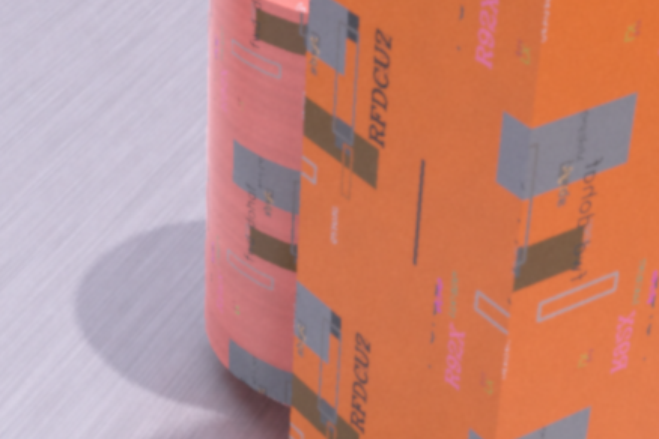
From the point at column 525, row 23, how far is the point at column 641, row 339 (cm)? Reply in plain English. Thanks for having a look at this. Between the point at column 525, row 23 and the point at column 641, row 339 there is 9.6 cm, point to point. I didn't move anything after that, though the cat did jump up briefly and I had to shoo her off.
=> 9.6 cm
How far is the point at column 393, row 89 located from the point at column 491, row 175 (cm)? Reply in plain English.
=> It comes to 3.3 cm.
